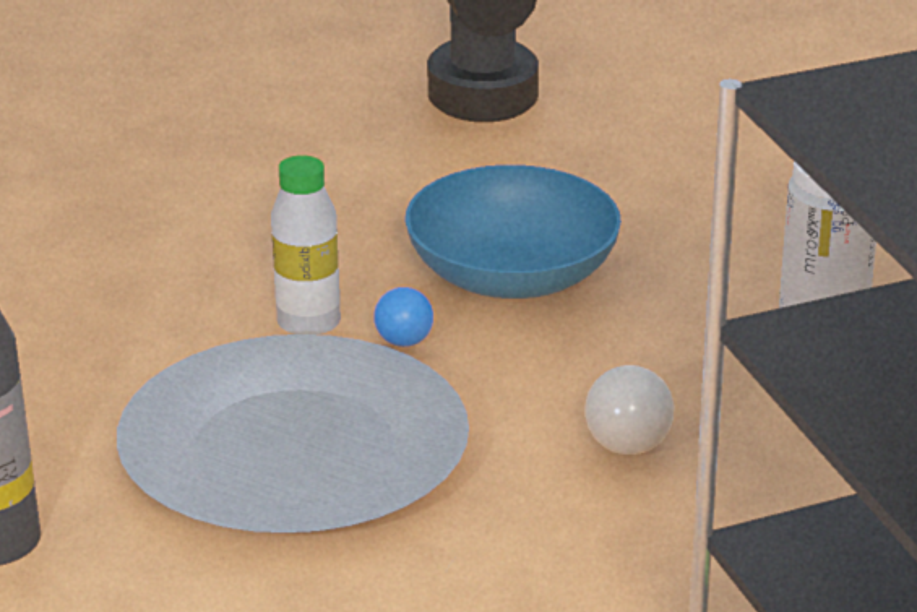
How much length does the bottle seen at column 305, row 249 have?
Around 0.12 meters

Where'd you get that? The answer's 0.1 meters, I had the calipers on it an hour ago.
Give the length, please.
0.1 meters

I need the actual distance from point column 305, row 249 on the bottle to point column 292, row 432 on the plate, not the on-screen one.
Around 0.11 meters

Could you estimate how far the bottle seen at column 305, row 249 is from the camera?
Around 1.43 meters

